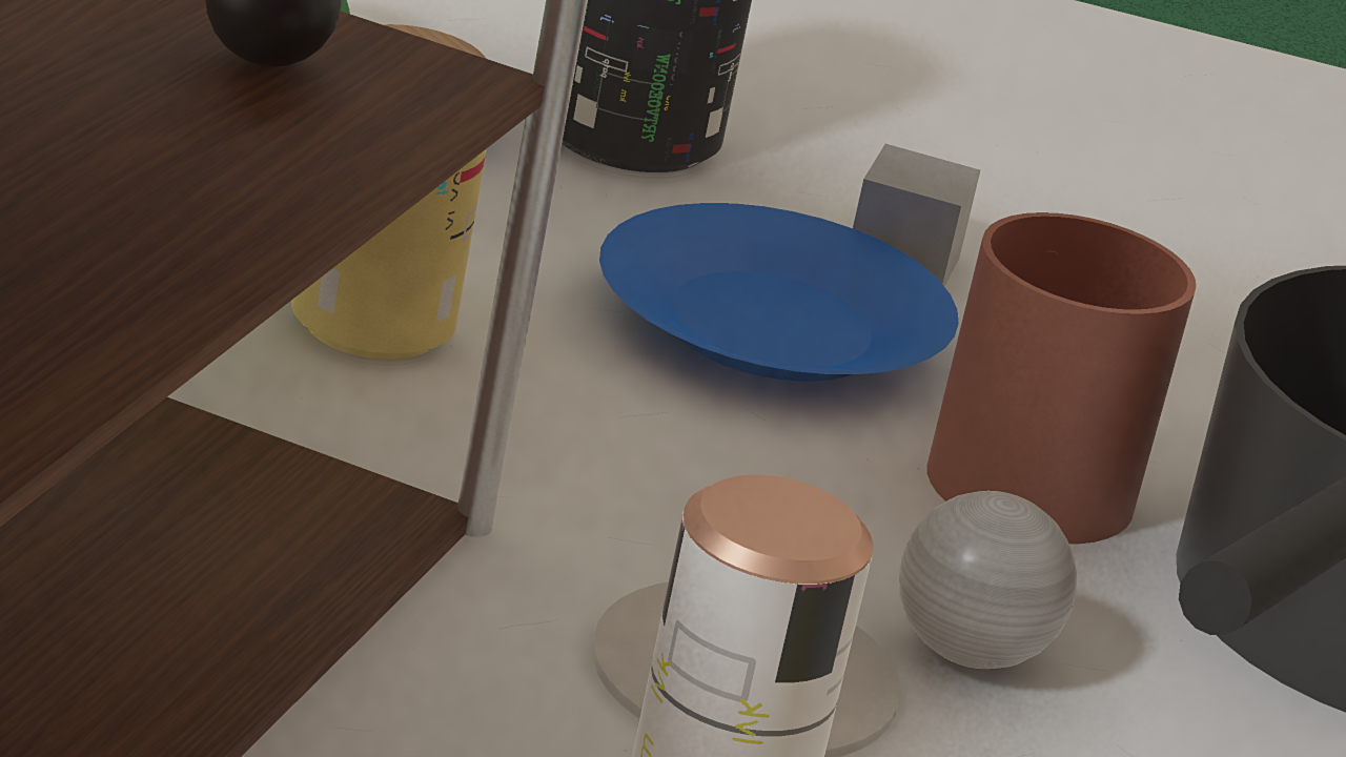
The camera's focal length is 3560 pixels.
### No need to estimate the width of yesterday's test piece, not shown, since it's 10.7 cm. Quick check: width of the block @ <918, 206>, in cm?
4.4

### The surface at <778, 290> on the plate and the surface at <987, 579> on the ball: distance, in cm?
27.8

